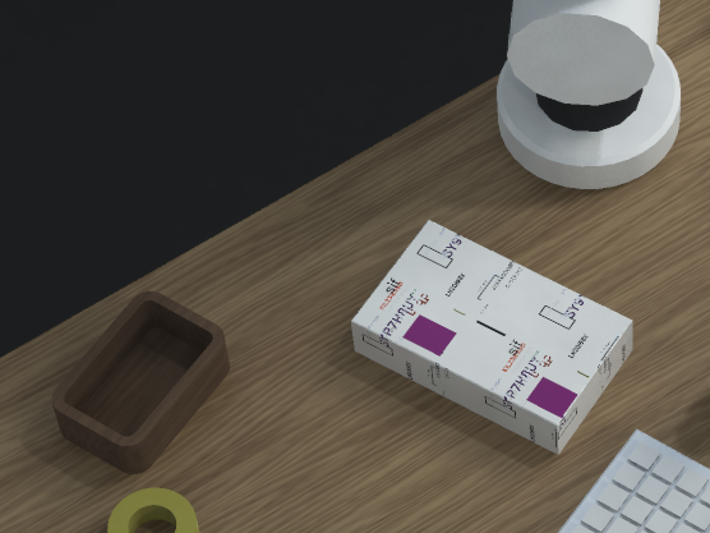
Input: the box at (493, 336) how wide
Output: 0.3 ft.
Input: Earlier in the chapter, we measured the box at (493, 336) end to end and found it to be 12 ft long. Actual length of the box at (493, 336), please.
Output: Roughly 0.6 ft. The 12 ft figure must have the wrong number or unit.
